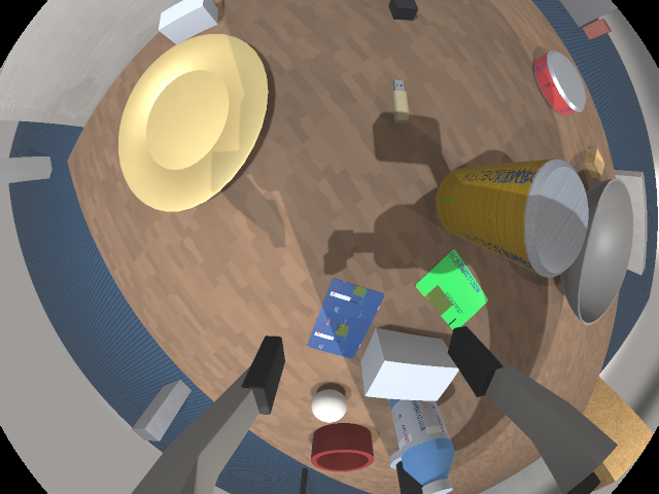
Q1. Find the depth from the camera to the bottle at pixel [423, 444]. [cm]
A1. around 16.4 cm

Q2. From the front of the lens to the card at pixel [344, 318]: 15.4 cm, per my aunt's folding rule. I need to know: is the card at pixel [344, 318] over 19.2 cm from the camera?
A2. no

